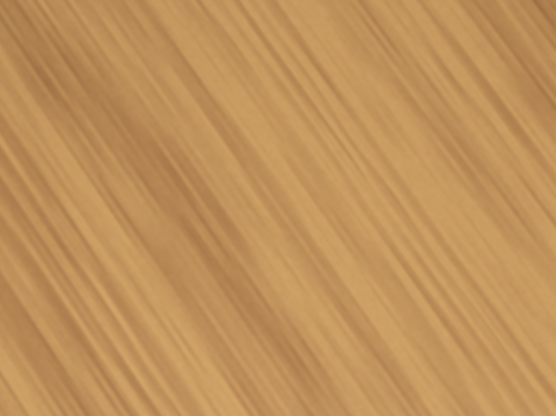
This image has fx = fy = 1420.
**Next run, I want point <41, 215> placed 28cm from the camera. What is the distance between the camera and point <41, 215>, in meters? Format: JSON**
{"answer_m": 0.349}

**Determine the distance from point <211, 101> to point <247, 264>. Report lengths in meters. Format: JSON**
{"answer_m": 0.042}

